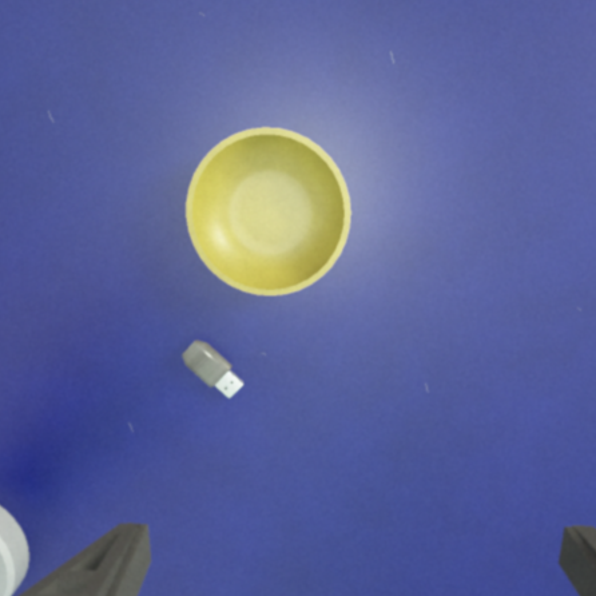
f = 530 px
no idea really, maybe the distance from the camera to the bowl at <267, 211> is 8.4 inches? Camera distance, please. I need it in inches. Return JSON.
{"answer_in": 11.6}

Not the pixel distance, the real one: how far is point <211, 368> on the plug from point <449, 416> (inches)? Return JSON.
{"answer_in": 5.8}

